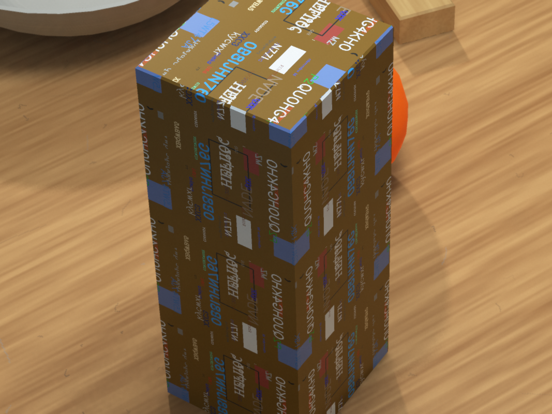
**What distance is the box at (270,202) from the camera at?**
roughly 72.6 centimetres

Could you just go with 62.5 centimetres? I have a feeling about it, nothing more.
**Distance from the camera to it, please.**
roughly 72.6 centimetres

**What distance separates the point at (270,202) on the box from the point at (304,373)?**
roughly 9.5 centimetres

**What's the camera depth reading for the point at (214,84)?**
roughly 71.4 centimetres

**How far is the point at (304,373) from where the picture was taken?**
roughly 79 centimetres

